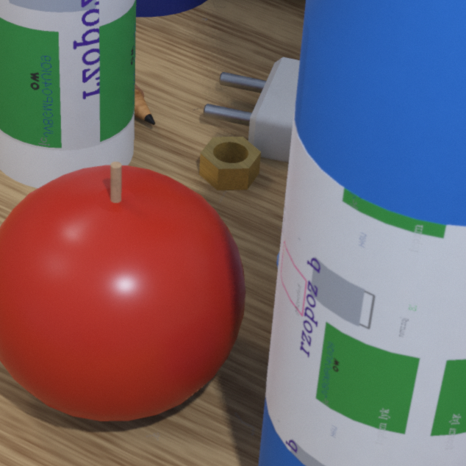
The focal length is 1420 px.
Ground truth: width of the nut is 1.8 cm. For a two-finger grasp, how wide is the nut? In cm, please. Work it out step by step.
Actual span ≈ 1.8 cm (from the question)
Answer: 1.8 cm
